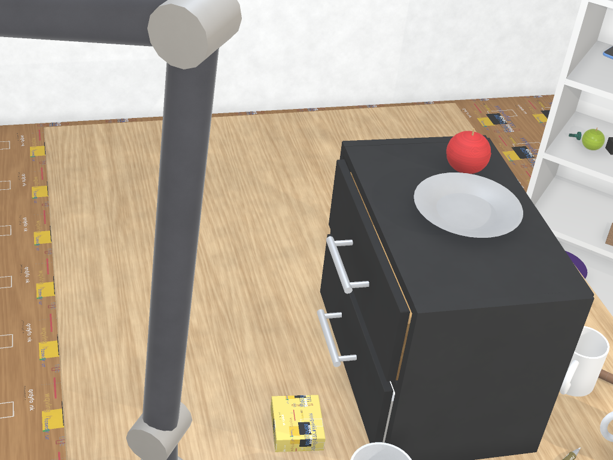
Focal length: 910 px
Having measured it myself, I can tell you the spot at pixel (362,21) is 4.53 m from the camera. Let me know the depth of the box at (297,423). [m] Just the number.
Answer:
1.64
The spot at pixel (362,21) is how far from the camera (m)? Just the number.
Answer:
4.53
